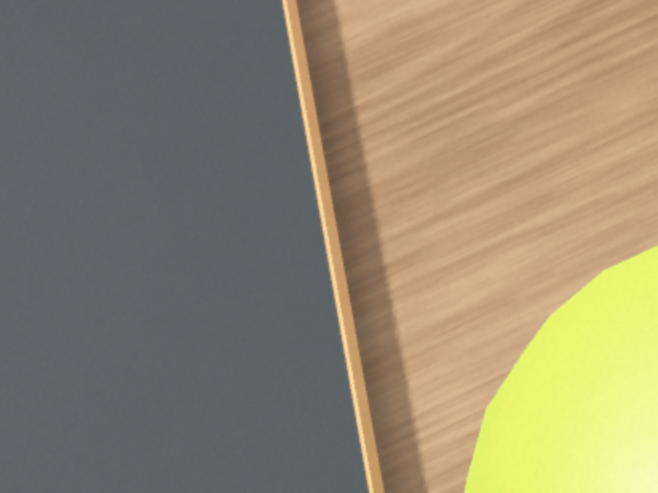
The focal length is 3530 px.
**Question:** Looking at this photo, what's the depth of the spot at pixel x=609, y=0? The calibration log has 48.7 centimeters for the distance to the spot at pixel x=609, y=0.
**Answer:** 48.7 centimeters

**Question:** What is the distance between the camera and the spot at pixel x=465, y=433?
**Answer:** about 44.5 centimeters

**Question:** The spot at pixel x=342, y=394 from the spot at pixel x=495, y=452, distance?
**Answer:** about 5.2 centimeters

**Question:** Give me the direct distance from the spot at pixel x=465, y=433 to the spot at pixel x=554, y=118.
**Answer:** about 5.2 centimeters

